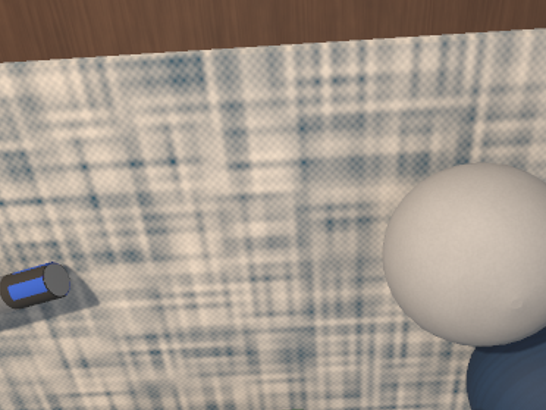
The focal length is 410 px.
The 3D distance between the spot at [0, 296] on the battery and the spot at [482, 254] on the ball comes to 6.5 inches.
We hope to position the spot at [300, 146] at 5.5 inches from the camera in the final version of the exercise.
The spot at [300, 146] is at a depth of 5.7 inches.
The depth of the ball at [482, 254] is 3.9 inches.
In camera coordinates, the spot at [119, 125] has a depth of 5.8 inches.
